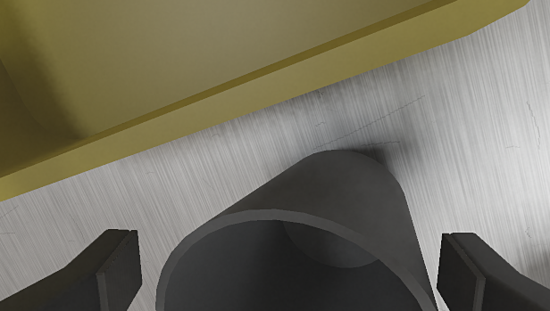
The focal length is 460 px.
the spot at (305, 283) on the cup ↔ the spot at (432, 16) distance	13.7 centimeters
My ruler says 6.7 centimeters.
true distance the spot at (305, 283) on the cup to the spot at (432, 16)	6.7 centimeters
